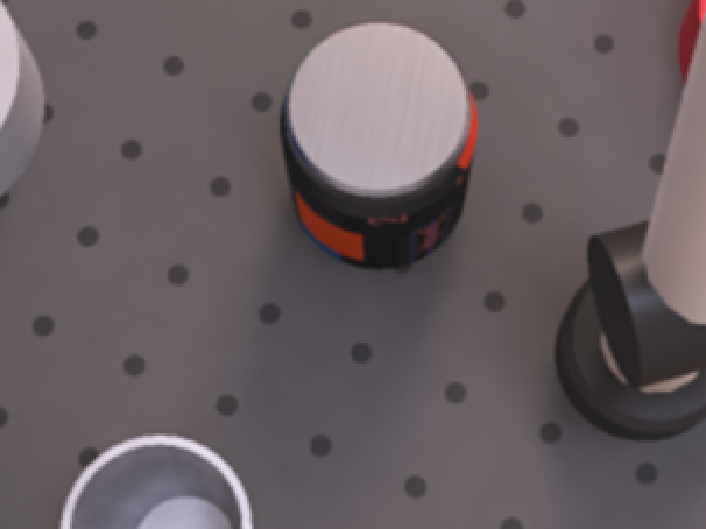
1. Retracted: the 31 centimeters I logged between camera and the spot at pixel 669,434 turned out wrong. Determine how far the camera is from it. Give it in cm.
61.7 cm
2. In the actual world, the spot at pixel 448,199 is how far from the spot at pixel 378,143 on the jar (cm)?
4.4 cm
